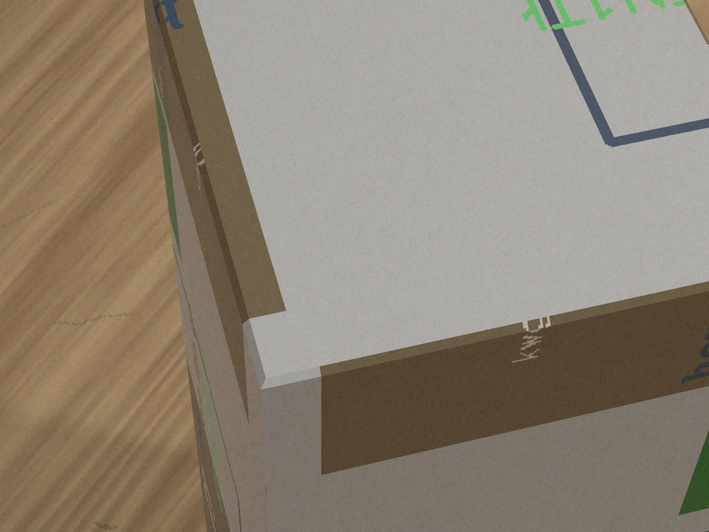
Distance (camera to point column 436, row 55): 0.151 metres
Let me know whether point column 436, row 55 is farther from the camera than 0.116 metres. yes
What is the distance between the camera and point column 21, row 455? 0.286 metres
